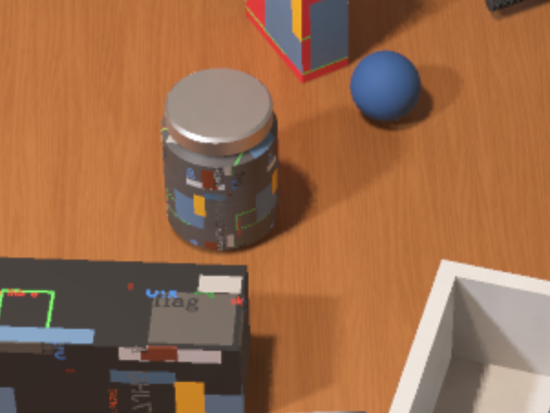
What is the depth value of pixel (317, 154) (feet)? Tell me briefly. 5.7 ft or so.
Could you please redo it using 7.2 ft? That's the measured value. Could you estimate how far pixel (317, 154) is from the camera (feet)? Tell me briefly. Using the given value, 7.2 ft.
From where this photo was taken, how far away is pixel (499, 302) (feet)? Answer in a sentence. The camera is 6.5 ft from pixel (499, 302).
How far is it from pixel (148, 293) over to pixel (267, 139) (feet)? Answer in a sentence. It comes to 0.6 ft.
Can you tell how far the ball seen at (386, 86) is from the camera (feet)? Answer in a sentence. It's 7.1 ft away.
